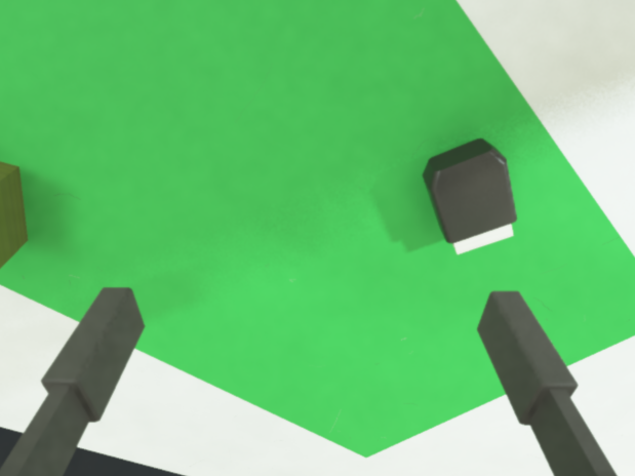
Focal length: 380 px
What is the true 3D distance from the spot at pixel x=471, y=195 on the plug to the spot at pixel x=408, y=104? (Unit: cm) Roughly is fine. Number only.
4
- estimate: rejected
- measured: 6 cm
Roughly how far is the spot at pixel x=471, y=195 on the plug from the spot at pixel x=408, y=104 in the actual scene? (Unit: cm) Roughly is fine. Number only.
6
